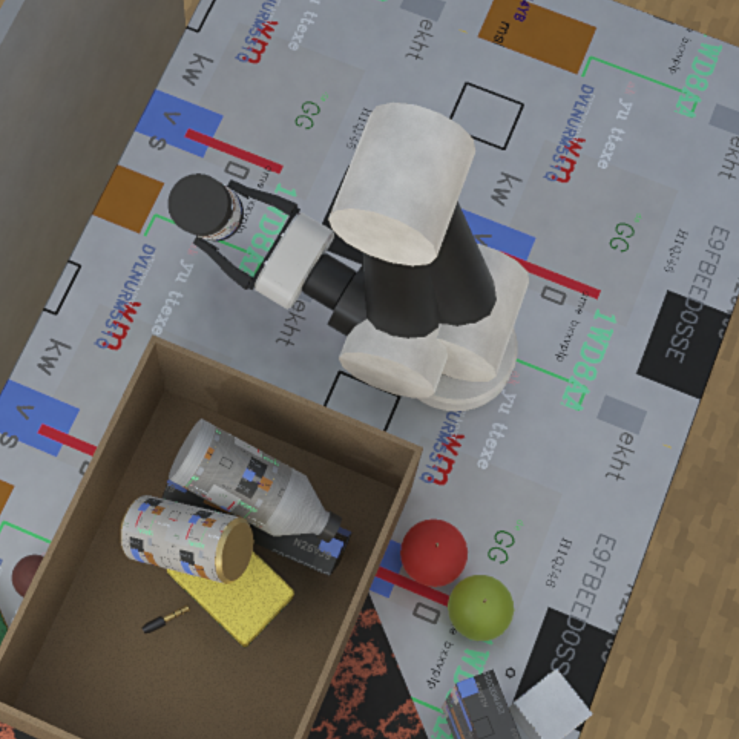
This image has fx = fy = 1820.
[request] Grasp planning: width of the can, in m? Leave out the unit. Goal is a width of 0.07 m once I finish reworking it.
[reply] 0.06
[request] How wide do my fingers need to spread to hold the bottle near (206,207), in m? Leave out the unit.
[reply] 0.06
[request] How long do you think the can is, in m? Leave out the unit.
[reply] 0.13
